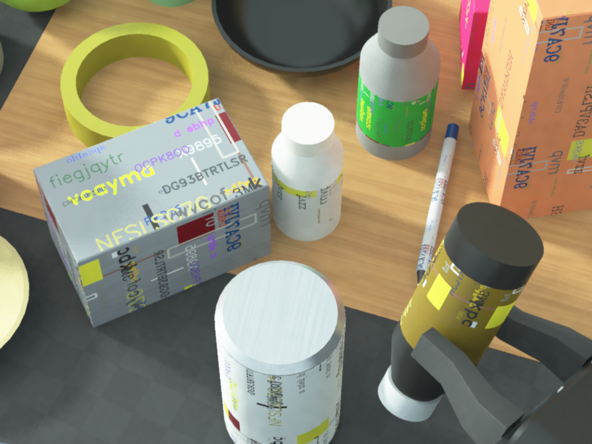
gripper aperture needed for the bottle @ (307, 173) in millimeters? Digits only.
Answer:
41
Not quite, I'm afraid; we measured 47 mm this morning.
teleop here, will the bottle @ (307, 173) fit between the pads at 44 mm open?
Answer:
No
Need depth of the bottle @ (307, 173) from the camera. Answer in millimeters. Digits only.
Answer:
927
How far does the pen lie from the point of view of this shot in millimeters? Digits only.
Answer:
1001
